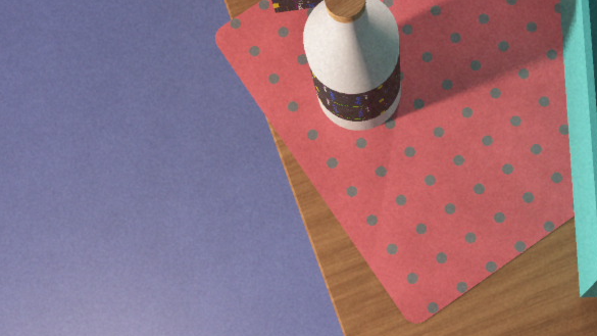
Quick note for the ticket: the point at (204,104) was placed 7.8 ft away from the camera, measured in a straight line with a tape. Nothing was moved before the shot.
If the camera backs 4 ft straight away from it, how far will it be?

11.8 ft

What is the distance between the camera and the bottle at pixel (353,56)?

4.2 ft

